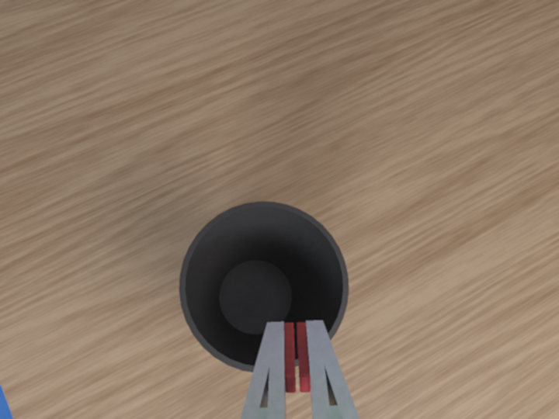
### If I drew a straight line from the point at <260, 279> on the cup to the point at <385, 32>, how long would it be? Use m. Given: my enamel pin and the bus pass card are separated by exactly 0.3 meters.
~0.257 meters

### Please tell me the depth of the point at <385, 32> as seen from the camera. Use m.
~0.39 meters

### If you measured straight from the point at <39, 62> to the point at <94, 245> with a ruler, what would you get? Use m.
~0.164 meters

